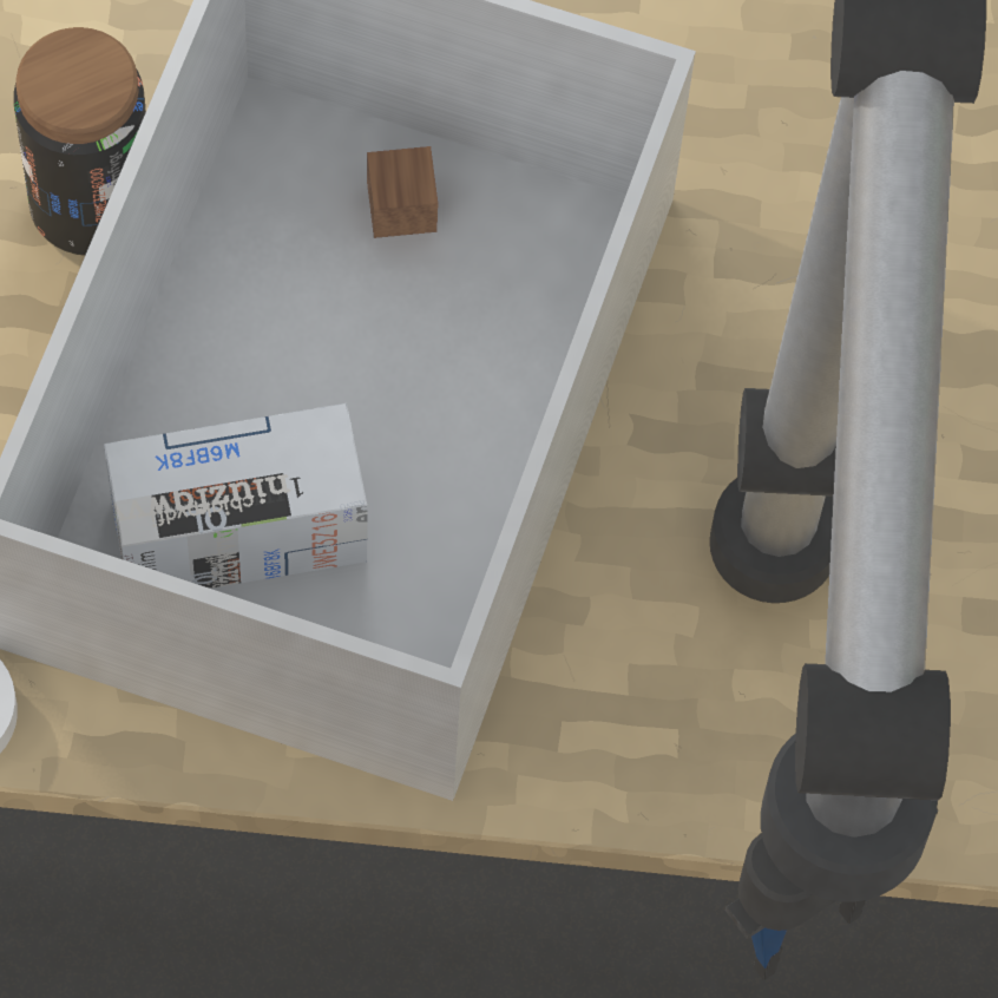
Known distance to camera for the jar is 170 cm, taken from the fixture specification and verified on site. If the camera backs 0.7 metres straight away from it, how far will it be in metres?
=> That comes to 2.4 metres.
